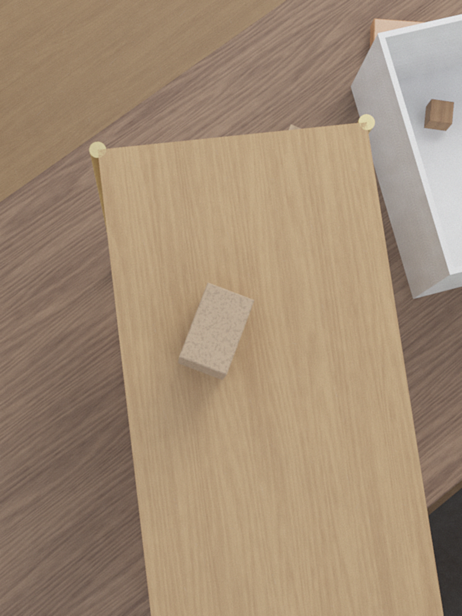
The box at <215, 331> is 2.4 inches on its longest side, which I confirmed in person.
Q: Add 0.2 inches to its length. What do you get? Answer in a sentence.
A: That would be 2.6 inches.
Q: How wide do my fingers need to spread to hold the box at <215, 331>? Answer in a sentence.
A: The true width of the box at <215, 331> is 1.3 inches.
